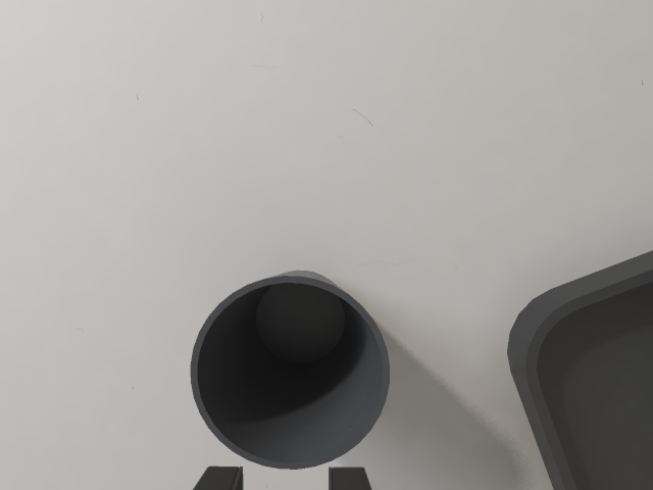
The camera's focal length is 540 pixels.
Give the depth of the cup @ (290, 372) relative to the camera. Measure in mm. 315
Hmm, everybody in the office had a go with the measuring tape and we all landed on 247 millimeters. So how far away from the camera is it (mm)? 247
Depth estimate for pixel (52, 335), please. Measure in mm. 259
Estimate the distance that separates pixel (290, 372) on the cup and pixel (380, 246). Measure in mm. 72
